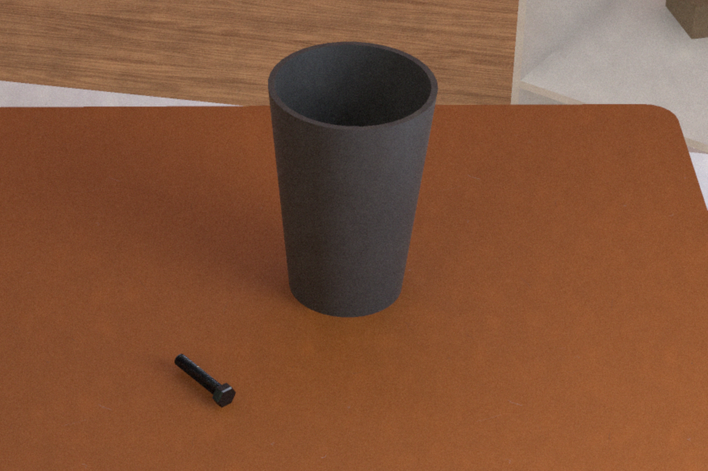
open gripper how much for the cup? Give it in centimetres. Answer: 6.6
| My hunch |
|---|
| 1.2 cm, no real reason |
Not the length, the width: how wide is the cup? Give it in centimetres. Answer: 6.6
